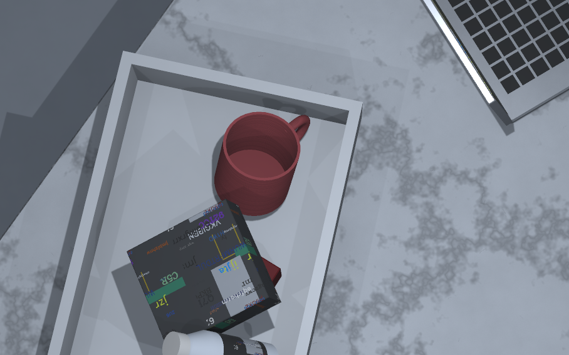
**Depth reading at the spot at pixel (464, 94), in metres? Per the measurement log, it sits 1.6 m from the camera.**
That's 1.6 m.

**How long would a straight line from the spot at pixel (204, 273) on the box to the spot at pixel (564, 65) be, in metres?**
Straight line: 0.34 m.

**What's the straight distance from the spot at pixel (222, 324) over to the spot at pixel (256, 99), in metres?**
It comes to 0.2 m.

